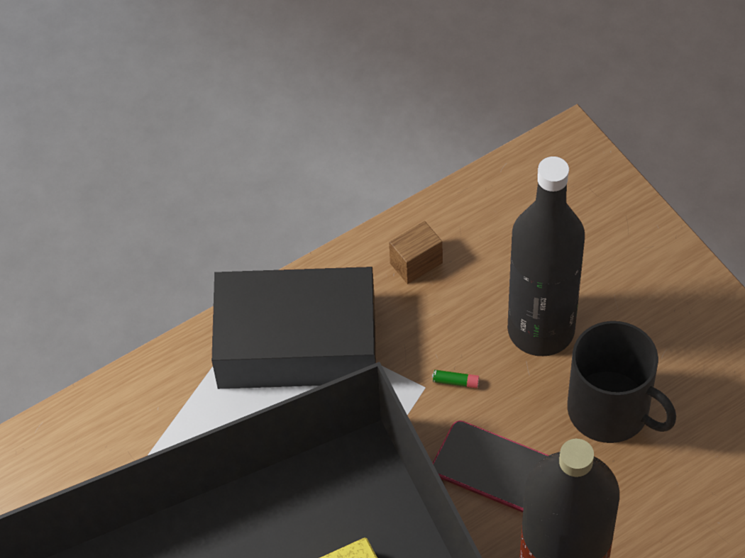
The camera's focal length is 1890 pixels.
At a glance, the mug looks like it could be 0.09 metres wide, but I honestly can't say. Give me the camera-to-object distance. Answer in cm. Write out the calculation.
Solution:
True size ≈ 9.8 cm
Endpoints: (568, 392), (656, 371)
Size in pixels = √((656 - 568)² + (392 - 371)²) = 90 px
Depth = focal length · true size / size in pixels = 1890 · 9.8 / 90 = 205.8 cm
